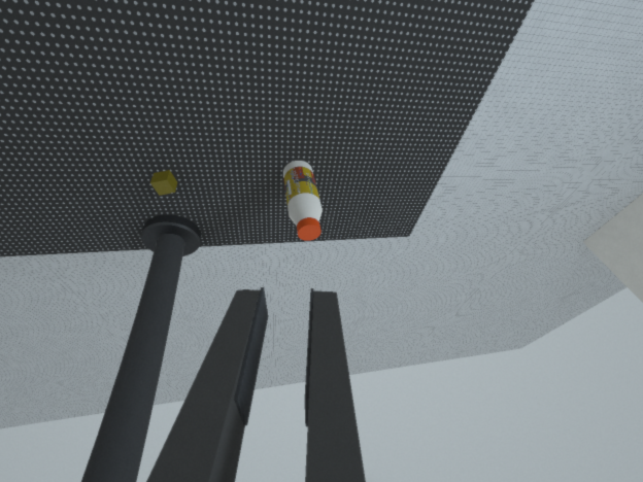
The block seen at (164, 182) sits 393 mm from the camera.
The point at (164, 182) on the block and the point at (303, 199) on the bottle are 194 mm apart.
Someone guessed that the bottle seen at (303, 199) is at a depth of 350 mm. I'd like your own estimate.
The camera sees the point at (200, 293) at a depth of 2120 mm.
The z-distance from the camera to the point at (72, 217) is 438 mm.
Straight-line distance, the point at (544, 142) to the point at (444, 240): 843 mm.
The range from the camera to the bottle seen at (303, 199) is 373 mm.
